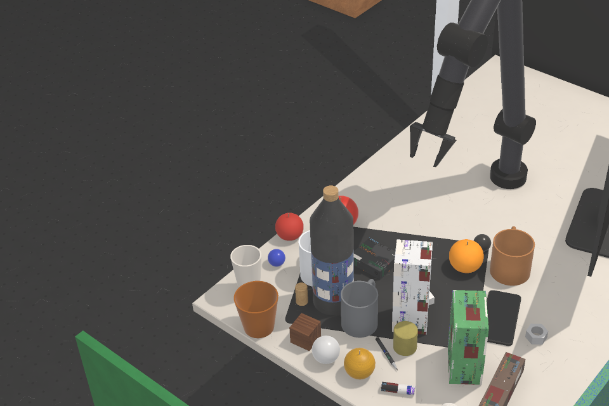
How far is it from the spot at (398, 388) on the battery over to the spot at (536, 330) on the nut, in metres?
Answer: Approximately 0.33 metres.
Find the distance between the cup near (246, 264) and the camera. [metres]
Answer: Approximately 2.16 metres.
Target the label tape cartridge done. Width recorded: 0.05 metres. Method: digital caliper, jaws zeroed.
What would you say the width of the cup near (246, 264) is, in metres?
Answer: Approximately 0.06 metres.
